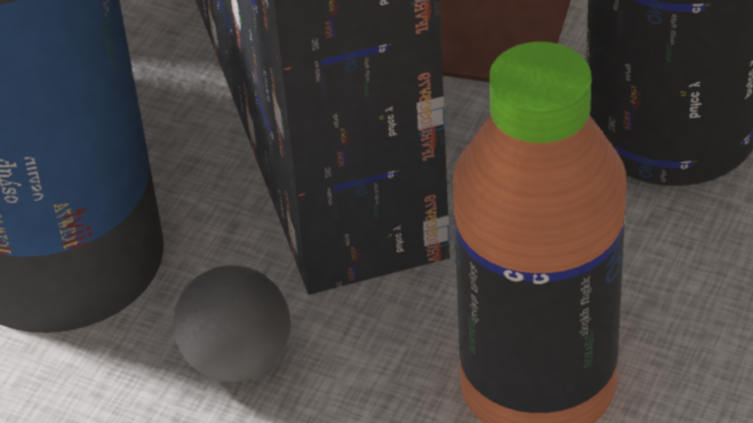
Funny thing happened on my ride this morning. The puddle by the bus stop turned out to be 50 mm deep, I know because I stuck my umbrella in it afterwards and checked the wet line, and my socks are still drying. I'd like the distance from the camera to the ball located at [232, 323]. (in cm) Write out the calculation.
Actual size ~ 3.9 cm
Endpoints: (173, 323), (290, 323)
Size in the image = 290 - 173 = 117 px
Focal length ~ 2170 px
Distance = focal length * actual size / size in the image = 2170 * 3.9 / 117 = 72.3 cm
